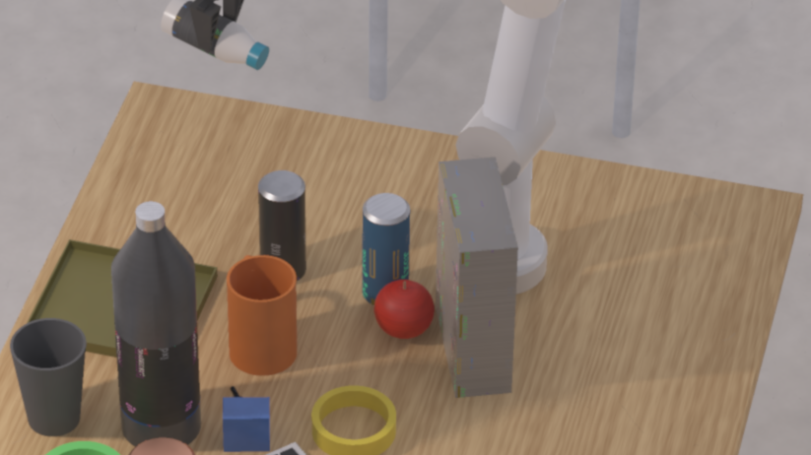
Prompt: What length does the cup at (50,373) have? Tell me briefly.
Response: 0.13 metres.

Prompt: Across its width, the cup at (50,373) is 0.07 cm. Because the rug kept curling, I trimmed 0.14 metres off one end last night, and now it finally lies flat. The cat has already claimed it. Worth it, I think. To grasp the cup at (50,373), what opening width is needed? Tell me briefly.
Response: It looks closer to 0.07 metres, so I'd double-check that 0.07 cm.

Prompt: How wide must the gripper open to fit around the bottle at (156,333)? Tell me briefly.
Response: 0.09 metres or so.

